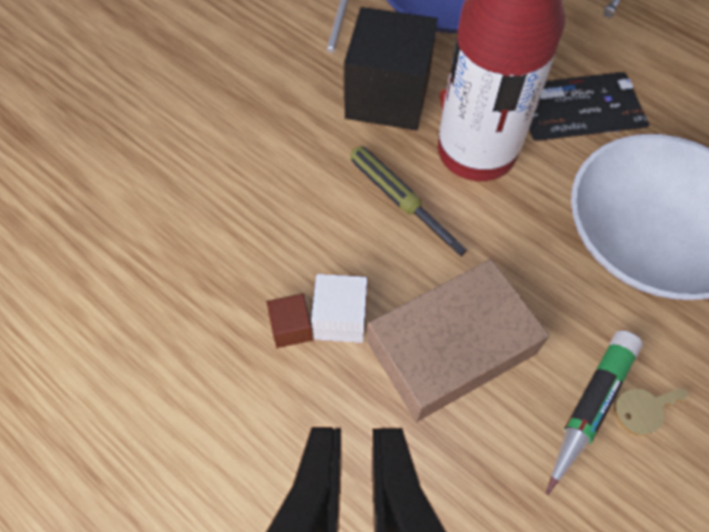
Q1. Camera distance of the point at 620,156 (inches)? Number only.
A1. 17.2

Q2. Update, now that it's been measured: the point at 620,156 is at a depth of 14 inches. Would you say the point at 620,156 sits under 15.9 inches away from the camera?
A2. yes

